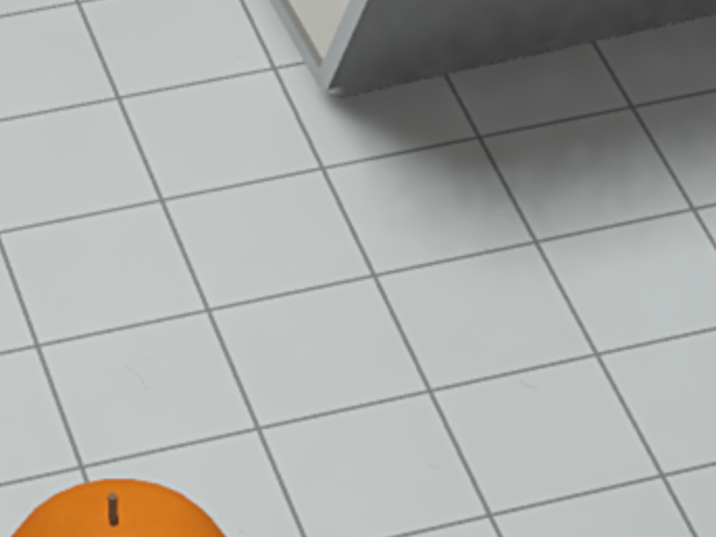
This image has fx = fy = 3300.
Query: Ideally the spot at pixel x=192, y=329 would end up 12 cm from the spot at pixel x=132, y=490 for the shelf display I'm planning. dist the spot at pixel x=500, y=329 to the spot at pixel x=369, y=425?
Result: 5.8 cm
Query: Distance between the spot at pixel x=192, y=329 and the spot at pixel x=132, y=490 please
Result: 14 cm
